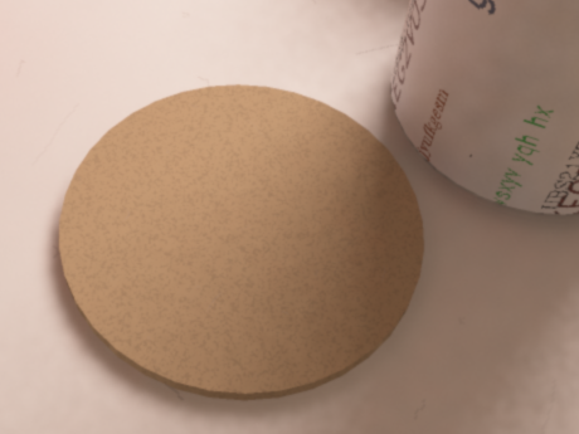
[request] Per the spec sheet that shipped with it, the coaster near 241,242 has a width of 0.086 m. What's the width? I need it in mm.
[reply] 86
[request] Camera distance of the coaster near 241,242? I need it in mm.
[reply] 209
